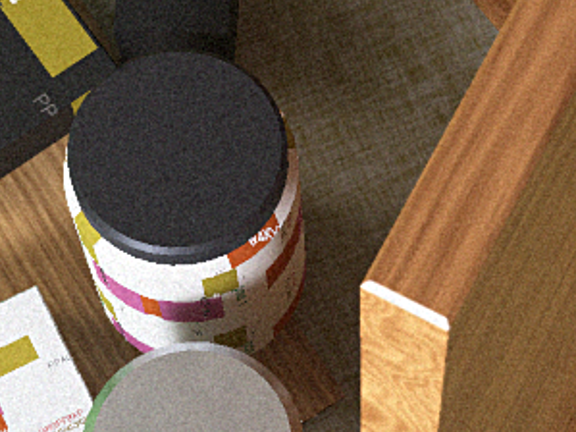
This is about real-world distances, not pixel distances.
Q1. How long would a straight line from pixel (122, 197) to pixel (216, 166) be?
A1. ~3.3 cm

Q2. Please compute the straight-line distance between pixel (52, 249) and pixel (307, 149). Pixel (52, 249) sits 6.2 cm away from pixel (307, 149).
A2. 6.2 cm

